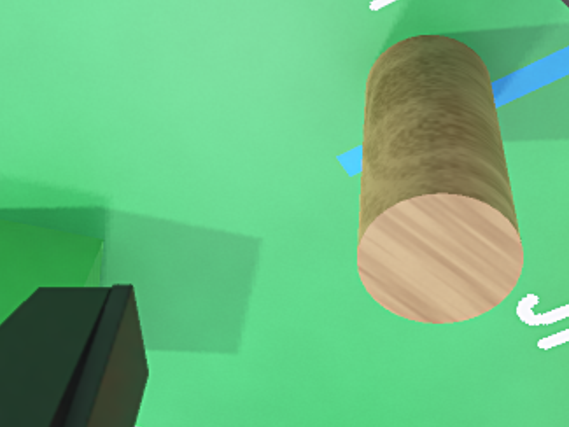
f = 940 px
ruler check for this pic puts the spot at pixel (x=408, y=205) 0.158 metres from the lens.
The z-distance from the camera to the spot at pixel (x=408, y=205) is 0.158 metres.
